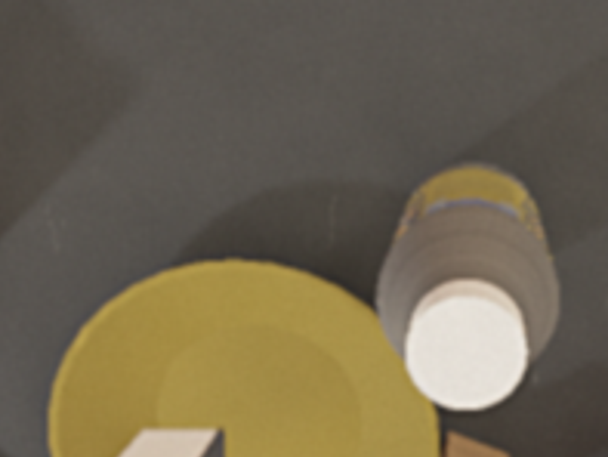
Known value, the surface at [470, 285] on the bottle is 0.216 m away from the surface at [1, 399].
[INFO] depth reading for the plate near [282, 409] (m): 0.304
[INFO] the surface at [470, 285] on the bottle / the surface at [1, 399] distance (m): 0.216
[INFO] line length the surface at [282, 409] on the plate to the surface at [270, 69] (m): 0.123
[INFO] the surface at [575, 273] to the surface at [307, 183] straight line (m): 0.1
